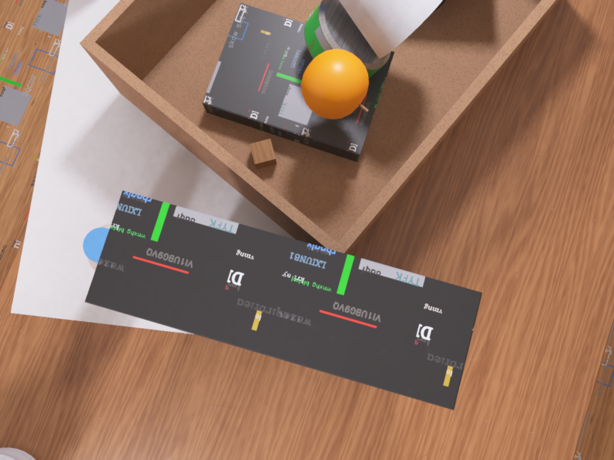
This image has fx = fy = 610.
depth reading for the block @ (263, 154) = 626 millimeters
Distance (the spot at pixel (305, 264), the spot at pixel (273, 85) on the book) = 349 millimeters
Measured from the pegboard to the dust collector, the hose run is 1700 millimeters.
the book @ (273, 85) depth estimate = 629 millimeters
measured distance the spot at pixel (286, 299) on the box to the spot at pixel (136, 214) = 93 millimeters
